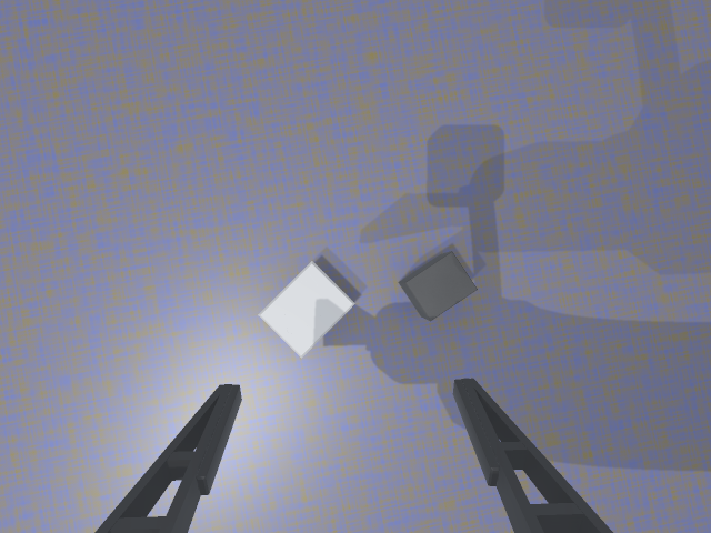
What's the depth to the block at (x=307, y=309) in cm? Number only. 22.5
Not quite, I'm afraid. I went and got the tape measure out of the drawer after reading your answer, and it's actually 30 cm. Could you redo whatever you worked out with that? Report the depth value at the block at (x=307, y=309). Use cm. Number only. 30
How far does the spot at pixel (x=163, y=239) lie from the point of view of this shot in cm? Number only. 32.5
